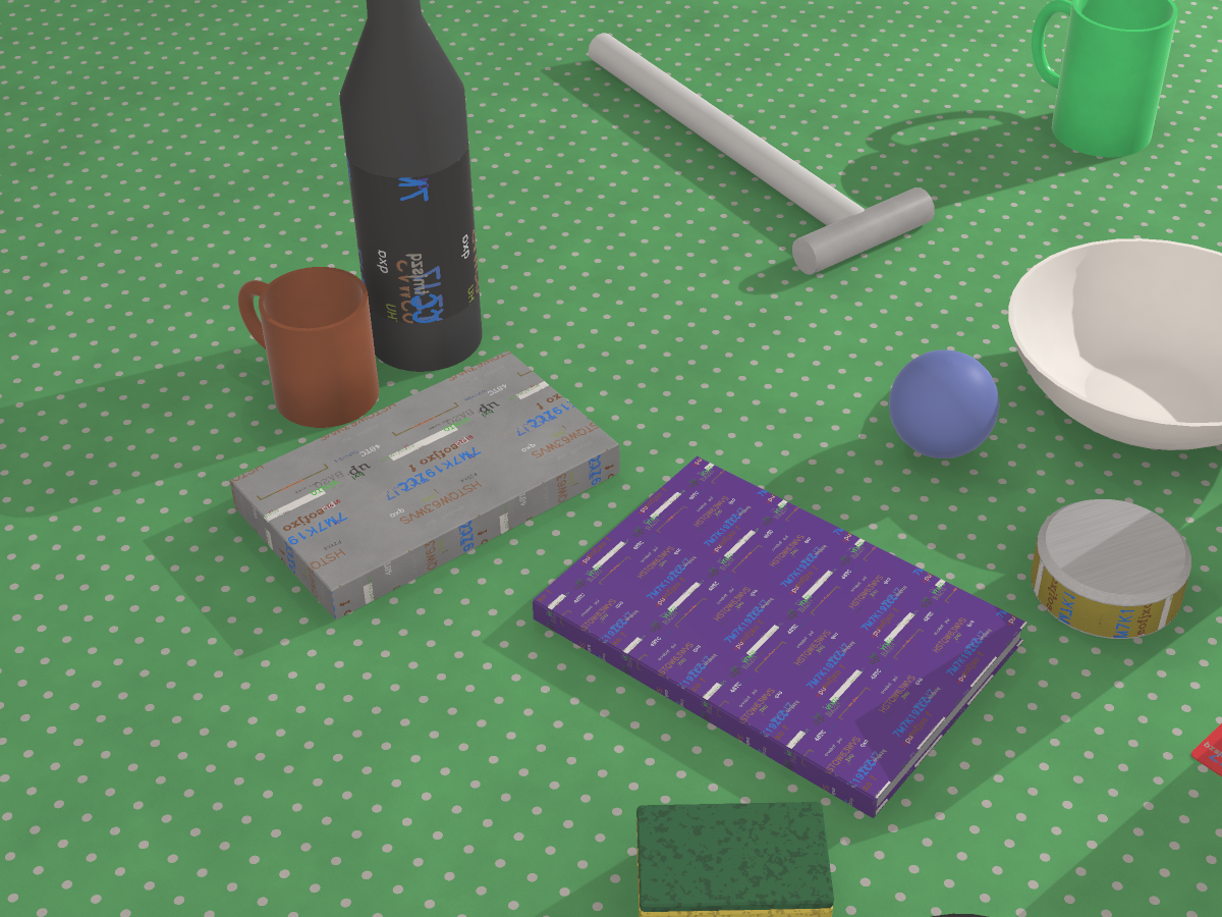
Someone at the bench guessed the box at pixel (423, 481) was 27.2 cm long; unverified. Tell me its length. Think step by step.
Depth ≈ 110.6 cm
Endpoints: (276, 553), (569, 401)
Size in the image = √((569 - 276)² + (553 - 401)²) = 330 px
Focal length ≈ 1830 px
Physical size = depth × size in the image / focal length = 110.6 × 330 / 1830 = 19.9 cm
